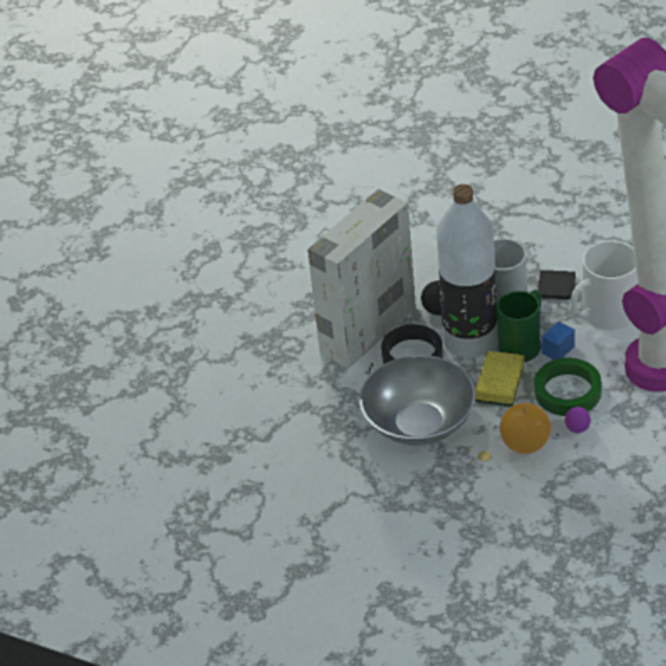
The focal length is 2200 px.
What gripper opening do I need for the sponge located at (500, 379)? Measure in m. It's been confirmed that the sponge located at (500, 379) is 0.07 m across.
0.07 m
